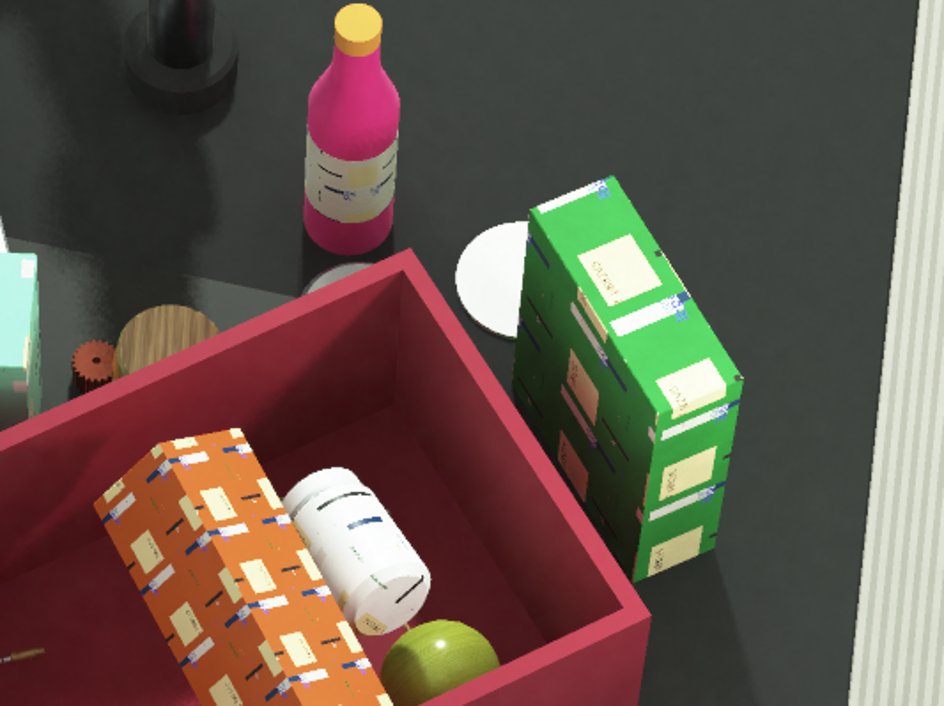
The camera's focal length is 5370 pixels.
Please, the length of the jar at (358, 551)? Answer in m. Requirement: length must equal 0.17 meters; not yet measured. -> 0.11
